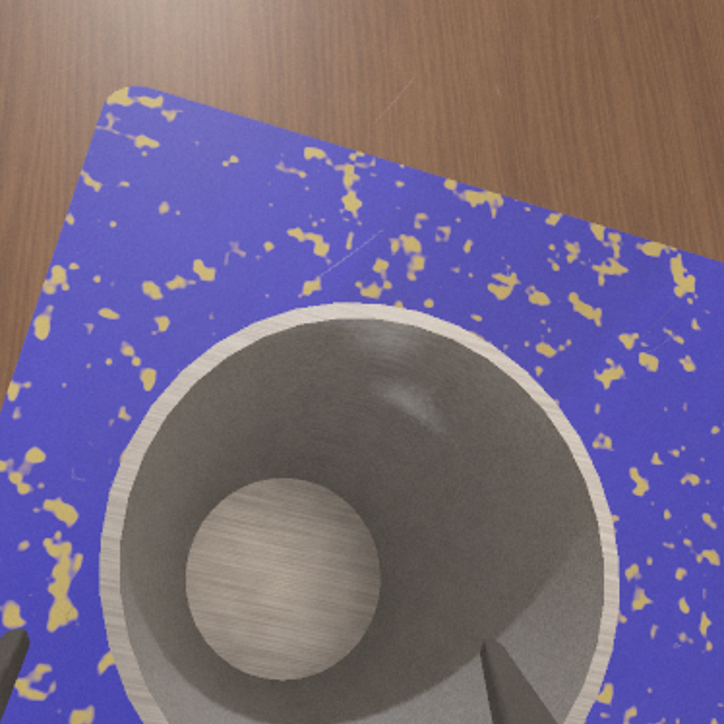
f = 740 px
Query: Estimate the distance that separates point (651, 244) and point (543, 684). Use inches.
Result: 7.9 inches.
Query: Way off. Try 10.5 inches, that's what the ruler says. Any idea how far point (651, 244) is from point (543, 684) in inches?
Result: 10.5 inches.
